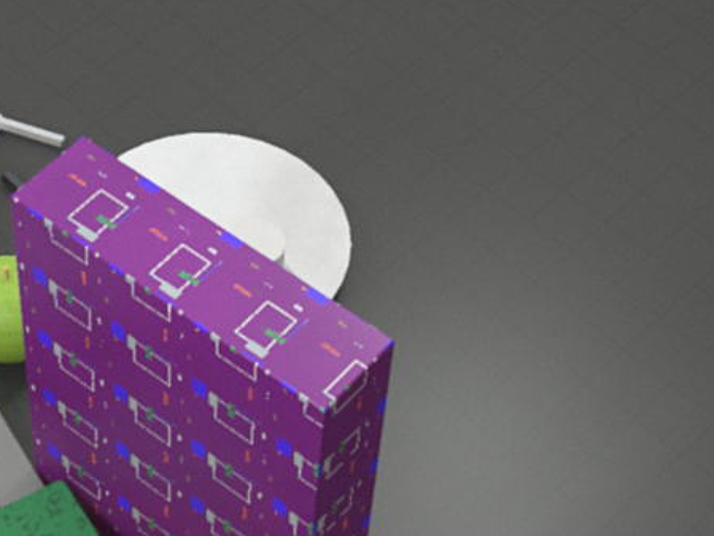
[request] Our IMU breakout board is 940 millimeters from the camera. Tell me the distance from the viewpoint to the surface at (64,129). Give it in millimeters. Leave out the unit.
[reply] 1360
